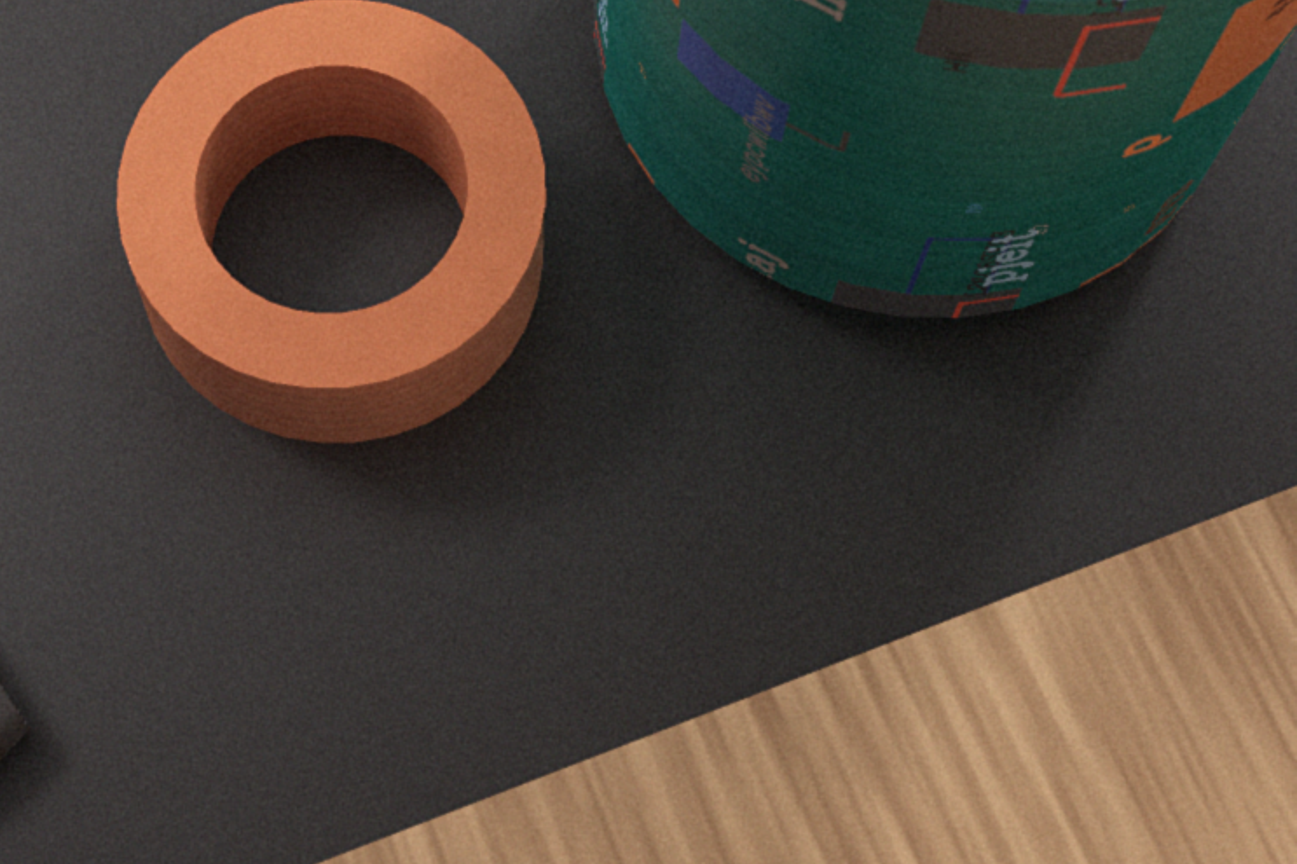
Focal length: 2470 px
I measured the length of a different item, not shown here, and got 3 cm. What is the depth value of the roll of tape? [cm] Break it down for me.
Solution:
True span ≈ 4.9 cm
Edge pixels: (119, 220), (543, 220)
Apparent span = 543 − 119 = 424 px
Depth = focal length × true span / apparent span = 2470 × 4.9 / 424 = 28.5 cm
